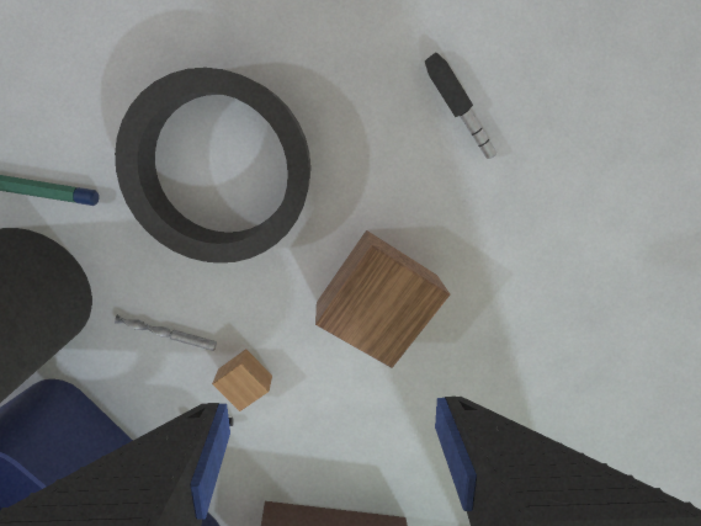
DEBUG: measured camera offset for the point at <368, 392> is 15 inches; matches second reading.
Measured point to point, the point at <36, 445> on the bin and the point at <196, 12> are 12.7 inches apart.
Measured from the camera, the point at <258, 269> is 13.3 inches away.
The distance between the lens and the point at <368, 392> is 15 inches.
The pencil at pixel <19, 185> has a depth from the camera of 11.7 inches.
